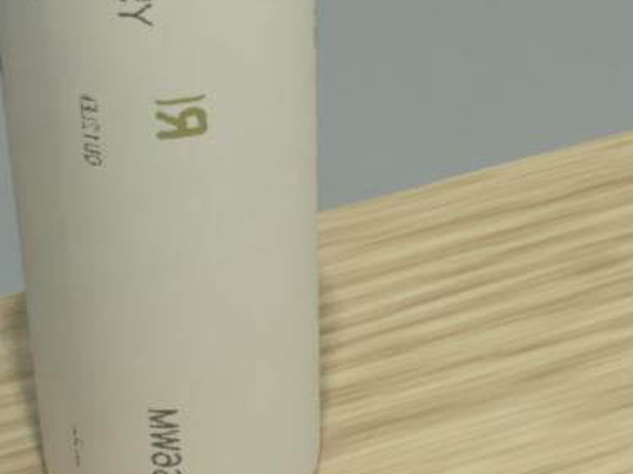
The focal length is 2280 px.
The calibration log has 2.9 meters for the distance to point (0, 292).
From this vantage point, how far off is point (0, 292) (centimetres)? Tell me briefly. The depth is 290cm.
